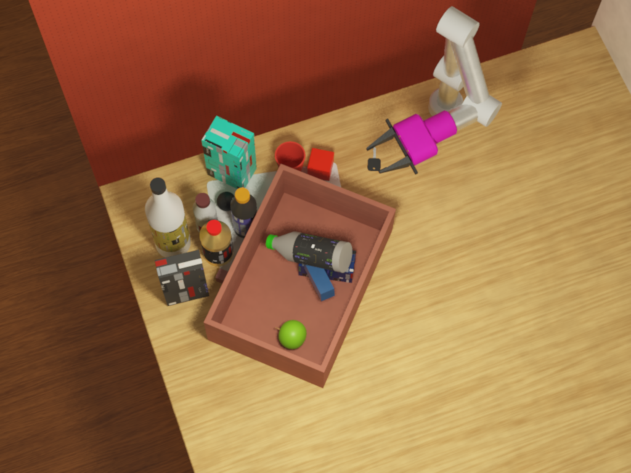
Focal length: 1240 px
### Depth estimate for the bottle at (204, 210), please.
2.55 metres

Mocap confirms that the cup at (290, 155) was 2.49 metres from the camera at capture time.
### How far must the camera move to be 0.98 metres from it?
1.51 metres

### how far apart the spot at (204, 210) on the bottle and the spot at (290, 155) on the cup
0.24 metres

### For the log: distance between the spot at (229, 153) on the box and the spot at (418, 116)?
0.36 metres

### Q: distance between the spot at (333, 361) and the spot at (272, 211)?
0.33 metres

